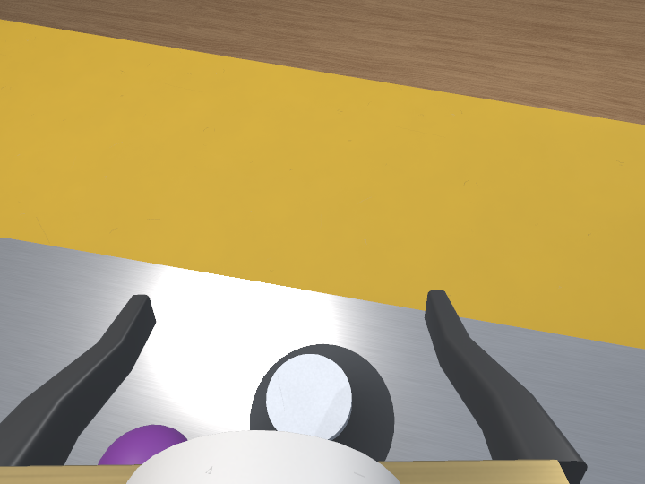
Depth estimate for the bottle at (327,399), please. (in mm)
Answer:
146 mm
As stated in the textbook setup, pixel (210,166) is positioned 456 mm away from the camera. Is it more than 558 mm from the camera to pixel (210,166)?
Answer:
no
